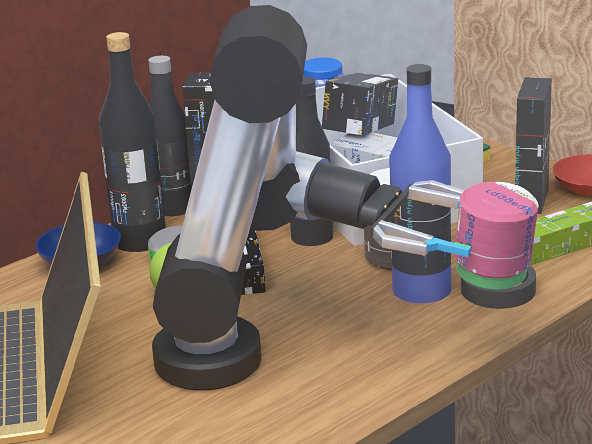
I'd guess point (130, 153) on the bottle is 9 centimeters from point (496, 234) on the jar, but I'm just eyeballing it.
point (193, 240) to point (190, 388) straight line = 18 centimeters
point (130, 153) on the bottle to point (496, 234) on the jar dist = 58 centimeters
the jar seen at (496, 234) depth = 153 centimeters
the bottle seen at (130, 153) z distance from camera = 189 centimeters
